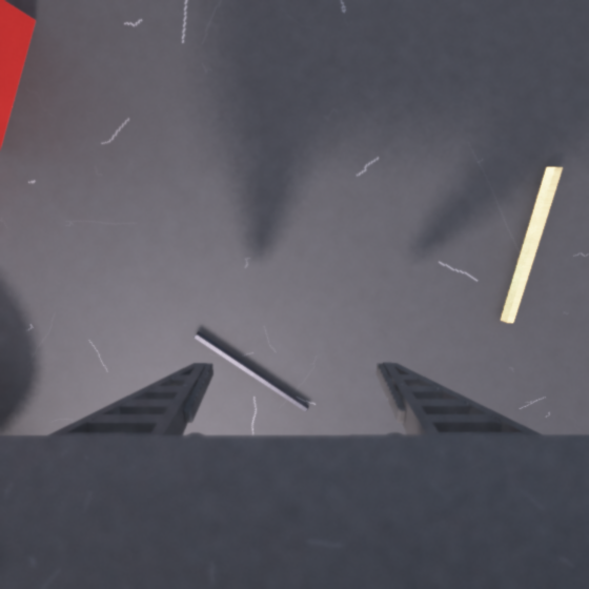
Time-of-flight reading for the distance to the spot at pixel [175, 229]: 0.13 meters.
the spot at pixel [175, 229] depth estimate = 0.13 meters.
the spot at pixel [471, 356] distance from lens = 0.15 meters.
